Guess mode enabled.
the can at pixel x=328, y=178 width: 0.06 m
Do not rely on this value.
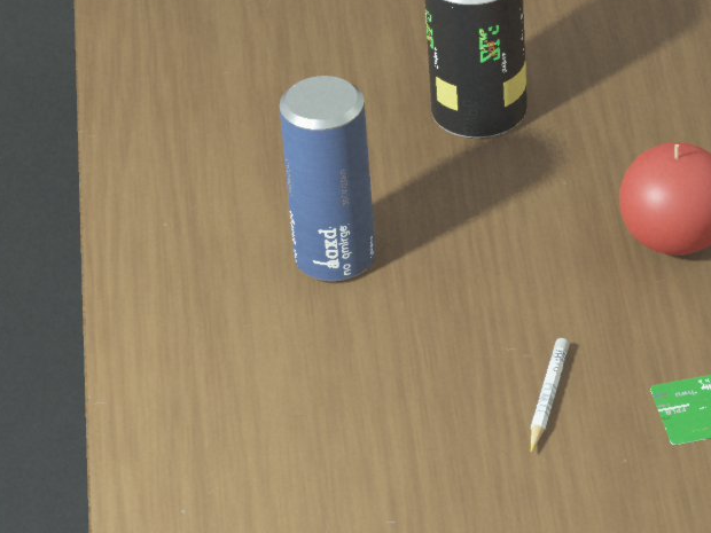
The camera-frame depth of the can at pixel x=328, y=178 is 1.97 m.
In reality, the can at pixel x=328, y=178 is 0.05 m wide.
